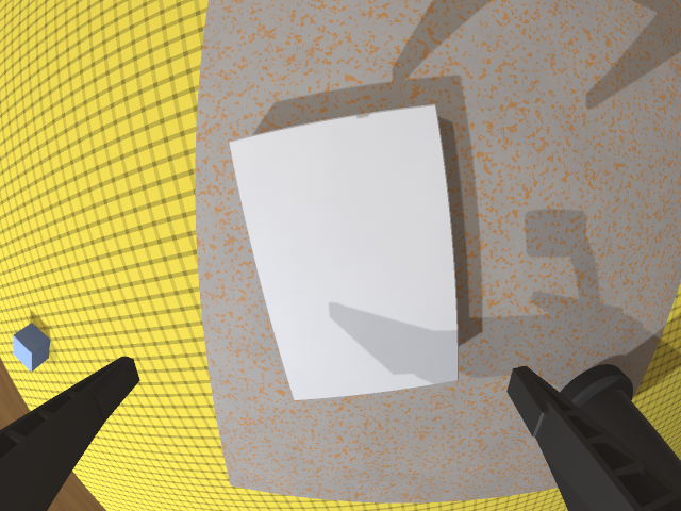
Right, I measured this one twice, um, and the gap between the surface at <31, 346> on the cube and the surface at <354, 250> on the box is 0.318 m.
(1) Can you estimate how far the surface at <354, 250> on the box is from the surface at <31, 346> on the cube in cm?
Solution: The answer is 31.8 centimetres.
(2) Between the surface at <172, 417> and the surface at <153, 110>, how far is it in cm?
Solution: Straight line: 25.6 centimetres.
